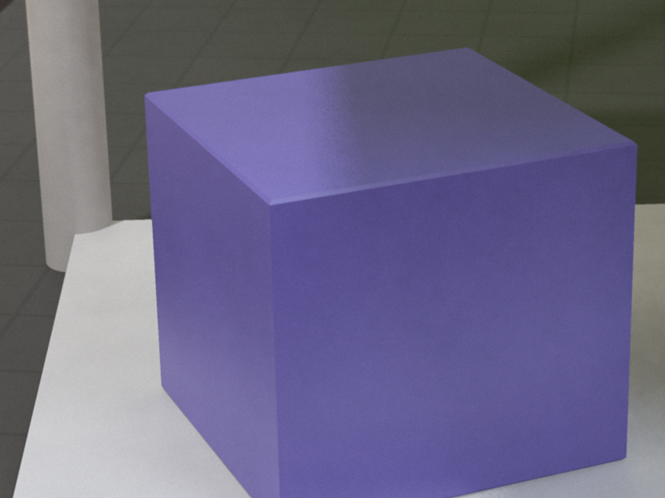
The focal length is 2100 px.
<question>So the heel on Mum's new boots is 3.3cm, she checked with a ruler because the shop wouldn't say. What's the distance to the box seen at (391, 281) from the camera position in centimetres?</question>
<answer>The depth is 46.1cm.</answer>
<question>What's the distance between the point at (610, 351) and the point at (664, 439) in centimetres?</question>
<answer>About 3.6cm, straight-line.</answer>
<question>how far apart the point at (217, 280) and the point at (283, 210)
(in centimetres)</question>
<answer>Estimated: 4.7cm.</answer>
